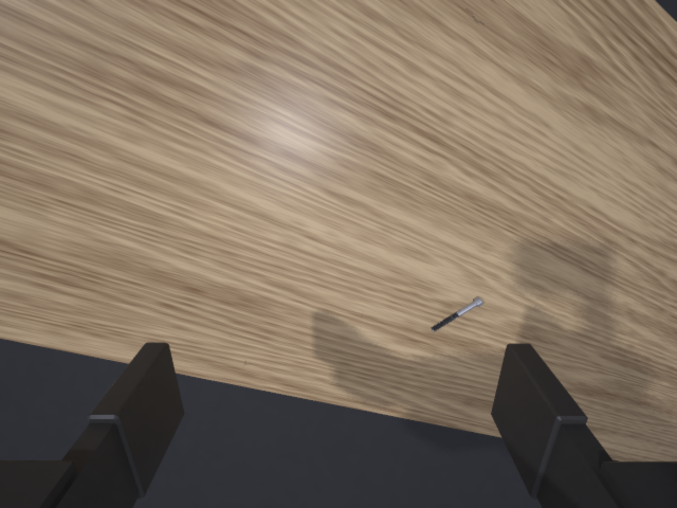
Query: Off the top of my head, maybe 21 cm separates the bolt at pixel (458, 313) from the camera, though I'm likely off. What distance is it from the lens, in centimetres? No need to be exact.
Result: The bolt at pixel (458, 313) sits about 18 cm away.
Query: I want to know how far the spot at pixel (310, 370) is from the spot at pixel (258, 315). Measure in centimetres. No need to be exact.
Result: They're about 4 cm apart.
